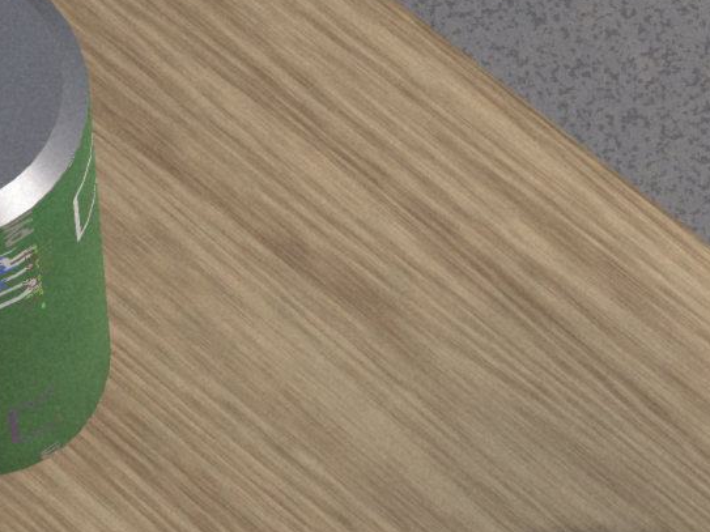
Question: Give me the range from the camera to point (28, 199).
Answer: 45.3cm

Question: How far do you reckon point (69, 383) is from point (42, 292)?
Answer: 5.6cm

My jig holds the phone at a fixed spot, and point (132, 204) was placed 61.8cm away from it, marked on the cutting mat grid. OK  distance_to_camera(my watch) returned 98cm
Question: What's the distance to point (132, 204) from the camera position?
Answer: 61.8cm

